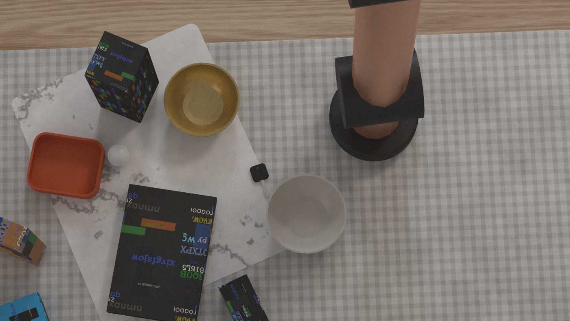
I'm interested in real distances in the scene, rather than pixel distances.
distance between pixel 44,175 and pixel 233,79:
1.1 feet
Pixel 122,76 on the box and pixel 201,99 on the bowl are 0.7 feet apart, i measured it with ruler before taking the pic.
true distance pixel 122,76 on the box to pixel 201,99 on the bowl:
0.7 feet
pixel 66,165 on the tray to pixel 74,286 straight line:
0.6 feet
